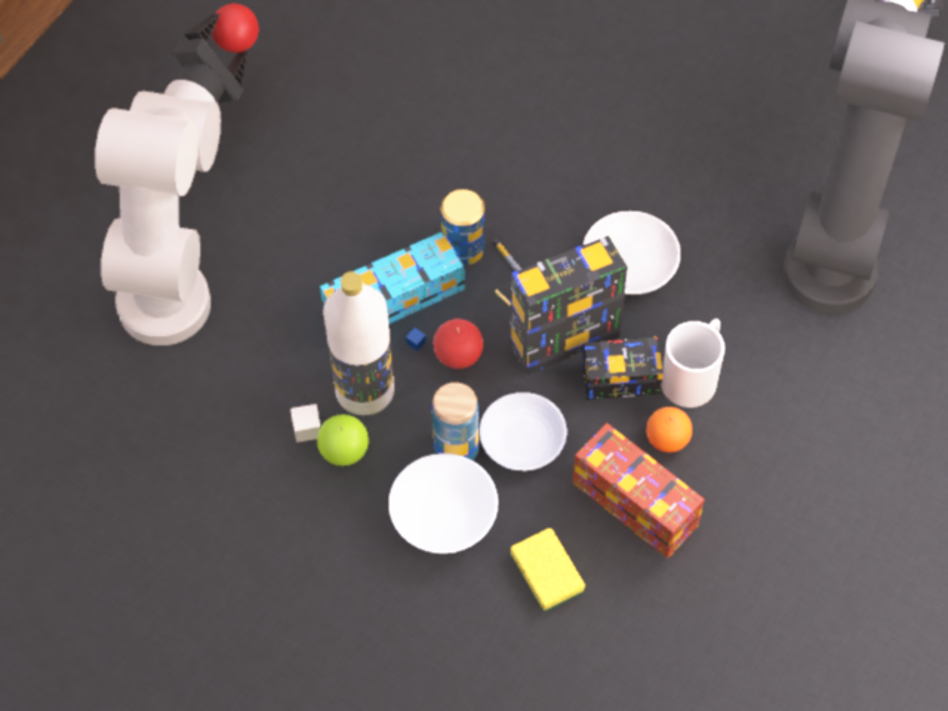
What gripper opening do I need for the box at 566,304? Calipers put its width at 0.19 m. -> 0.19 m.
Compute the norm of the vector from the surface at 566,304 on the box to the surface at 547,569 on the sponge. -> Roughly 0.39 m.
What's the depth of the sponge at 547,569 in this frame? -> Roughly 2.69 m.
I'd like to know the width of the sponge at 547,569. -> Roughly 0.07 m.
